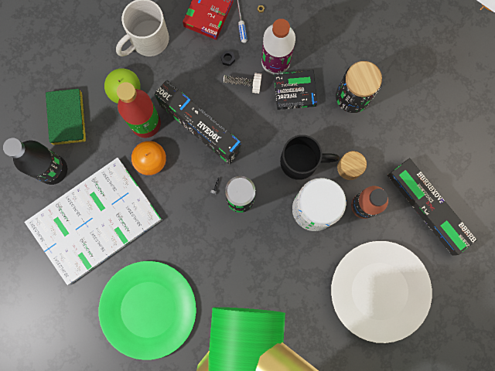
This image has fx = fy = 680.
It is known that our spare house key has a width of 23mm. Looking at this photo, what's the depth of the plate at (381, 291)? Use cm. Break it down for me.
True size ~ 18.8 cm
Endpoints: (331, 292), (431, 292)
Apparent size = 431 - 331 = 100 px
Depth = focal length * true size / apparent size = 680 * 18.8 / 100 = 127.8 cm
